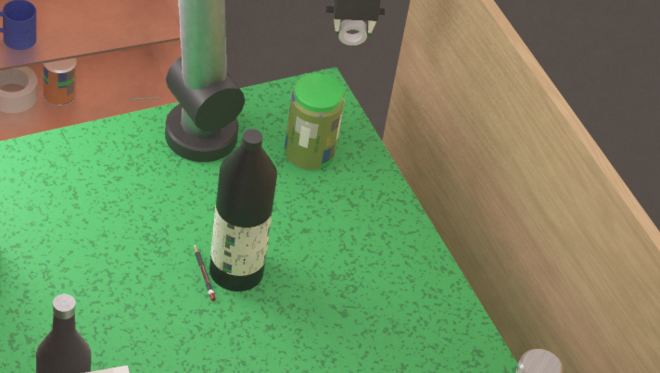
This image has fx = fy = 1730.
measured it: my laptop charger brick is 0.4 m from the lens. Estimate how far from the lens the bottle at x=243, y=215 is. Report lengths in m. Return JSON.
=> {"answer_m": 2.62}
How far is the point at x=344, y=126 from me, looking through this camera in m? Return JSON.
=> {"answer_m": 3.03}
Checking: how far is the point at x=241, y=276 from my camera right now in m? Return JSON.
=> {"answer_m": 2.73}
